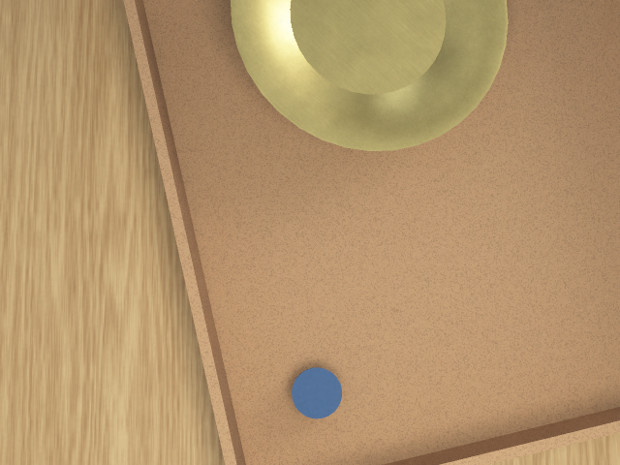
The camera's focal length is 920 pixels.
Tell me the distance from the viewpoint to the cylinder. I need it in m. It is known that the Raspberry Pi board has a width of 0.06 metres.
around 0.692 metres

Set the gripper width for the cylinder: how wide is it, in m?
around 0.037 metres

